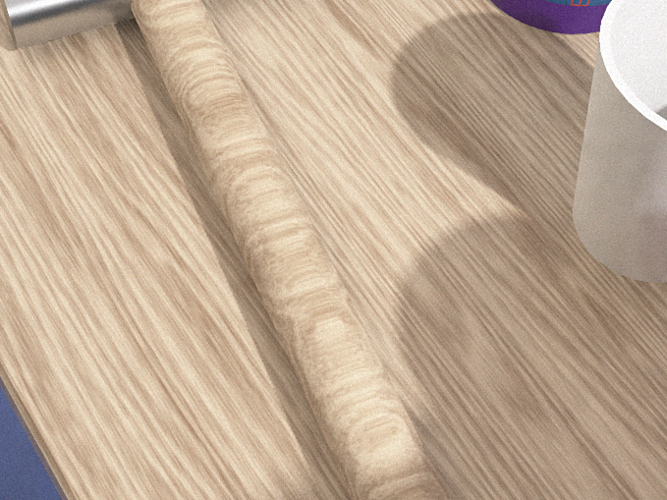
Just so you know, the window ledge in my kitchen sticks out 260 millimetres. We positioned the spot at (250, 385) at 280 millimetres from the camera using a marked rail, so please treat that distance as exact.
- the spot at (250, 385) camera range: 280 millimetres
